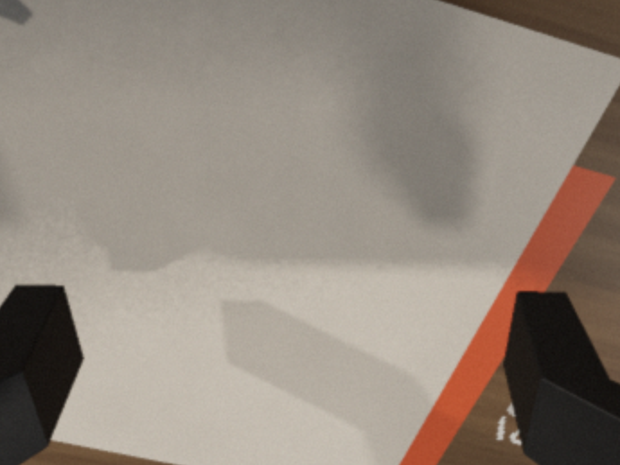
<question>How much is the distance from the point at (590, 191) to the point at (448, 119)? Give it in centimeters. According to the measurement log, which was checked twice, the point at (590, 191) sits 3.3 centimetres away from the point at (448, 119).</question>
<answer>It's 3.3cm.</answer>
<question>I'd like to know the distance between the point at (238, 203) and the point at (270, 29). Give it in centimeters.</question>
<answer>3.7cm</answer>
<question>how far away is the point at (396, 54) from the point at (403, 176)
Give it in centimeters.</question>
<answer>2.5cm</answer>
